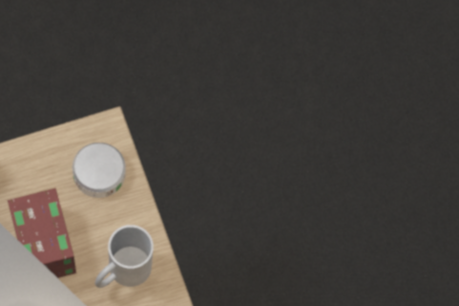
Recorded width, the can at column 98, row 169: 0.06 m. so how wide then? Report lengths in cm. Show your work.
Actual size ~ 6.0 cm (as stated)
There's nothing to calculate: the width is 6.0 cm.
